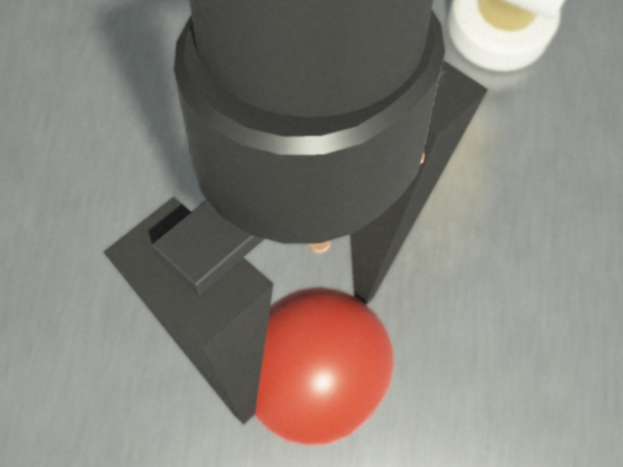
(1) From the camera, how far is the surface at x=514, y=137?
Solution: 0.671 meters
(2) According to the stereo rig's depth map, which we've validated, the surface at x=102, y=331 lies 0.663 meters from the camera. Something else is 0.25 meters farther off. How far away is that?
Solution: 0.913 meters
